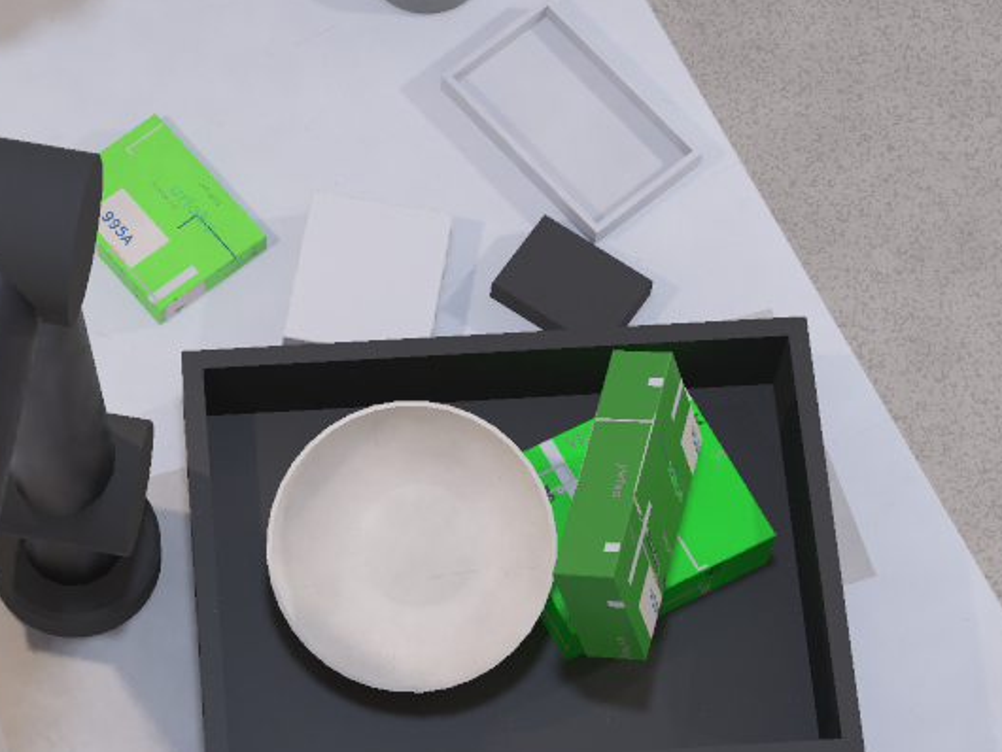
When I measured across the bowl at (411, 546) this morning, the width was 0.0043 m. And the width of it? I think there's been a mix-up: it looks like 0.18 m, not 0.0043 m.
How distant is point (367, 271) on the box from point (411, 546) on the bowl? 0.2 m
